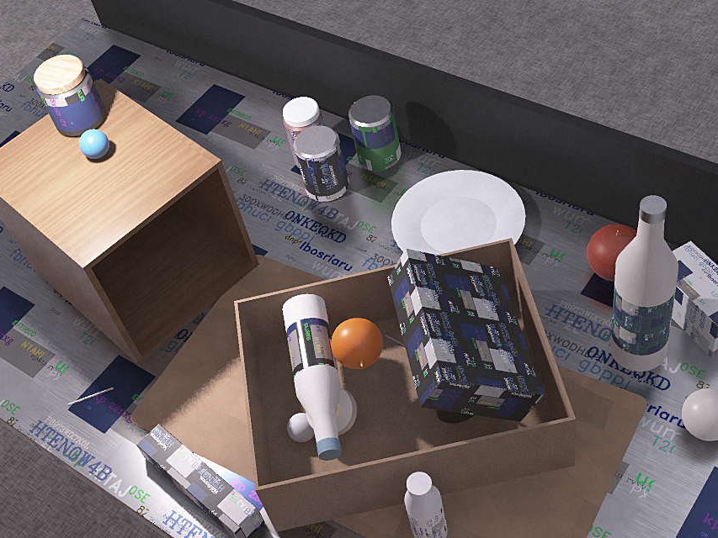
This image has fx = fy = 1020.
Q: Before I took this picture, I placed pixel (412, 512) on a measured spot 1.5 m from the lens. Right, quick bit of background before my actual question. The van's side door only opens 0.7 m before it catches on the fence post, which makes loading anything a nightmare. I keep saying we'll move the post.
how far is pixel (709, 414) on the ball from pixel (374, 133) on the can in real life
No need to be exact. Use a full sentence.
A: A string stretched from pixel (374, 133) on the can to pixel (709, 414) on the ball would measure 0.8 m.
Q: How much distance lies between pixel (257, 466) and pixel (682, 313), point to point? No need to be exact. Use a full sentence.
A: The distance from pixel (257, 466) to pixel (682, 313) is 0.8 m.
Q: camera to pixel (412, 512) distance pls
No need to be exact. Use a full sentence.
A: The depth of pixel (412, 512) is 1.5 m.
